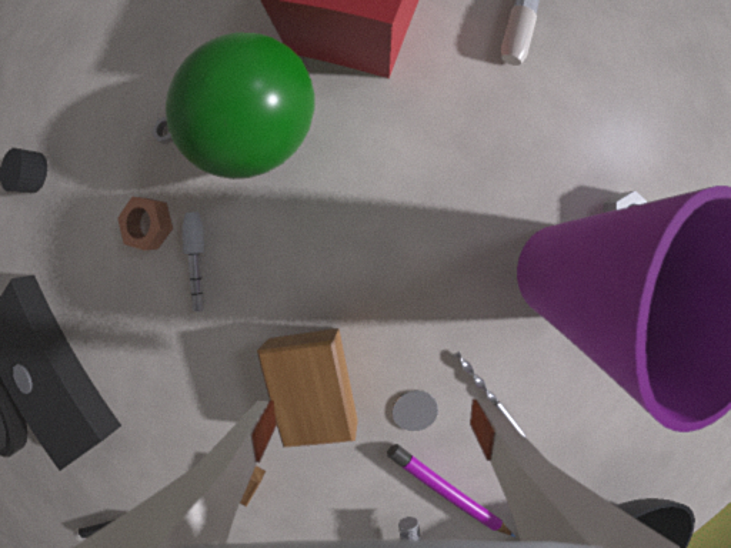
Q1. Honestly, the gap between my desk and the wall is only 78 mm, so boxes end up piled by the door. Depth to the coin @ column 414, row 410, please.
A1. 186 mm.

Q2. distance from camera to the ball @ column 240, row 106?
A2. 116 mm.

